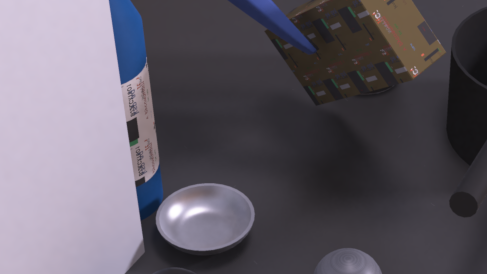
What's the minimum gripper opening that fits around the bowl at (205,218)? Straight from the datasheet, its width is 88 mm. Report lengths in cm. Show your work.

Physical size = 8.8 cm (given)
No estimate is needed, so the answer is 8.8 cm.
